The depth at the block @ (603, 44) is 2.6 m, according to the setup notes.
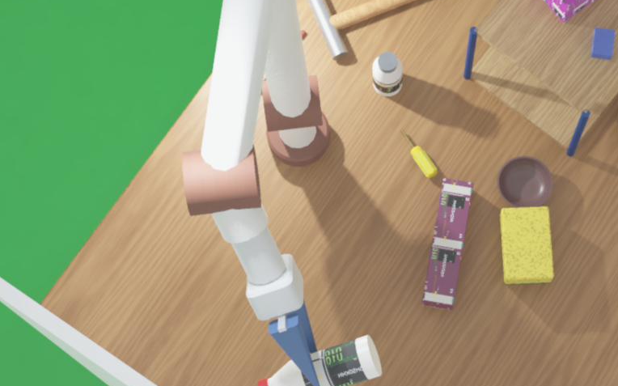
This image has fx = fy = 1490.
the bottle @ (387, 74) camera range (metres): 2.8
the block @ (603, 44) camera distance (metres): 2.6
